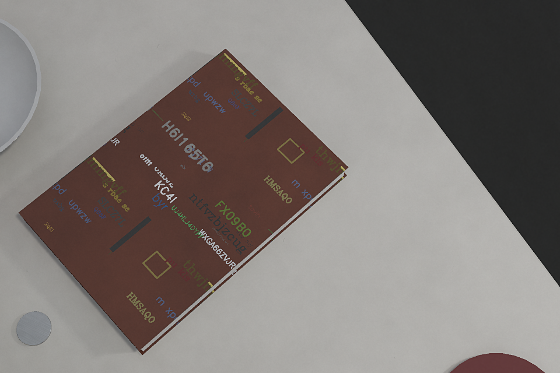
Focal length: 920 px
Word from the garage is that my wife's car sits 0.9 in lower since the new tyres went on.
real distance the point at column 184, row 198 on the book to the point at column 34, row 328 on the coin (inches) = 5.5
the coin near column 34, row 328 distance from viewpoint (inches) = 25.3
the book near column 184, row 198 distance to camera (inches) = 26.2
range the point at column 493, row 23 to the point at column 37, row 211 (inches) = 24.8
